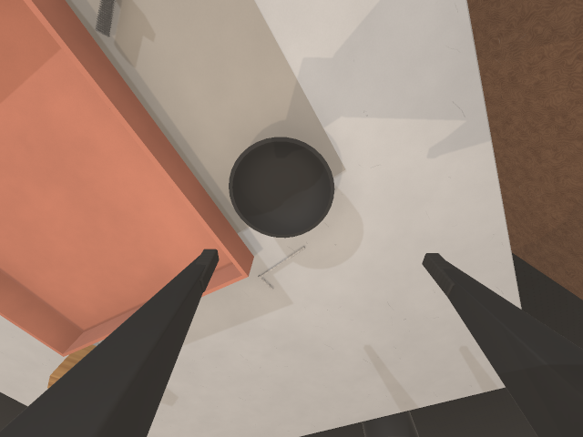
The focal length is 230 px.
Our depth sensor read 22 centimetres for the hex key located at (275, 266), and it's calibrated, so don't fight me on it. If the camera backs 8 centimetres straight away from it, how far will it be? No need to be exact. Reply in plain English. It works out to 30 centimetres.
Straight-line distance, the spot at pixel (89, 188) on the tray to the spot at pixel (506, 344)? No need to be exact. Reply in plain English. Measured in 3D, the distance from the spot at pixel (89, 188) on the tray to the spot at pixel (506, 344) is 27 centimetres.
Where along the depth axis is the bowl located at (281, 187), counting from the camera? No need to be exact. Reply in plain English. The bowl located at (281, 187) is at a depth of 18 centimetres.
